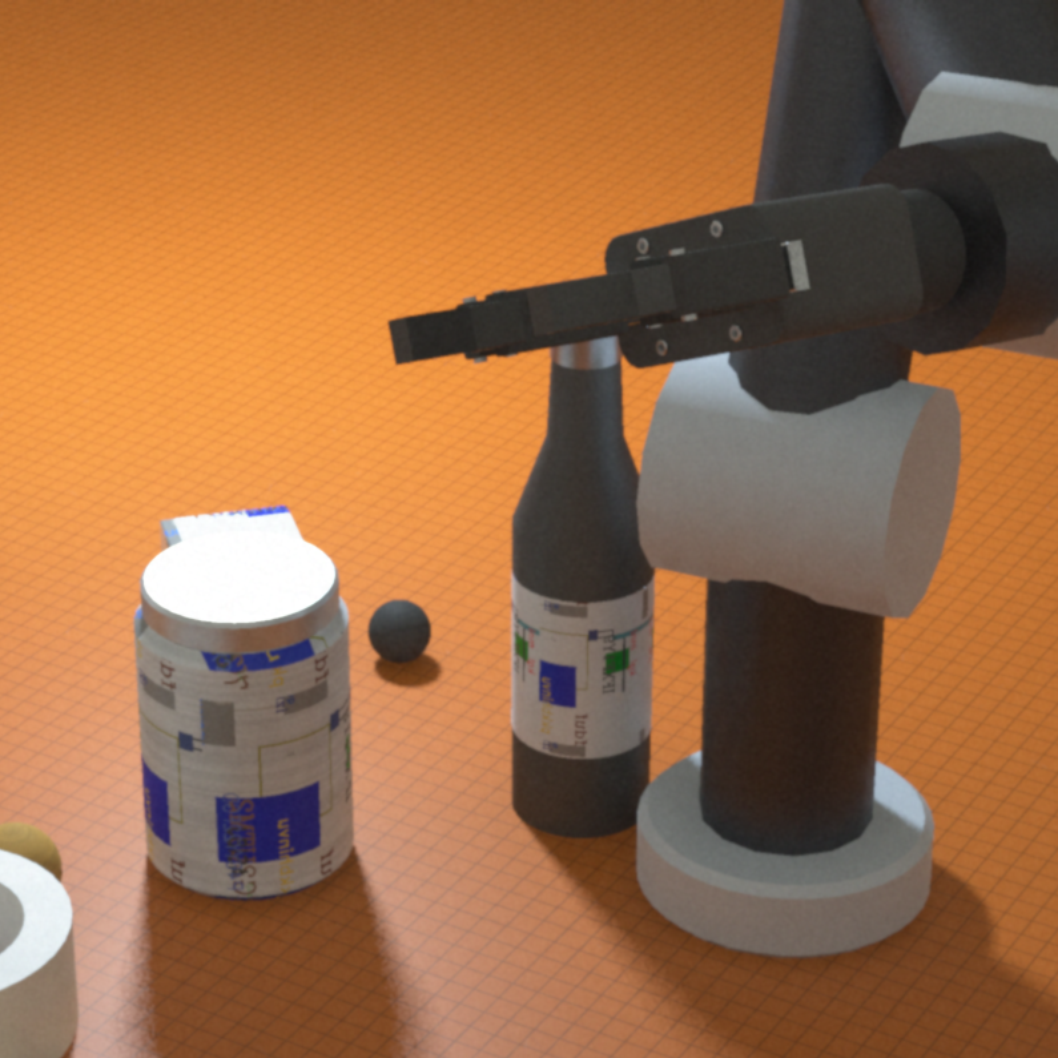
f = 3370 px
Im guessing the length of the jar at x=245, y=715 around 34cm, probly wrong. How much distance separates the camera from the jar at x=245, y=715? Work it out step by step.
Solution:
Real size ≈ 15.3 cm
Edge pixels: (236, 532), (253, 900)
Apparent size = √((253 - 236)² + (900 - 532)²) = 368 px
Distance = focal length × real size / apparent size = 3370 × 15.3 / 368 = 140.1 cm
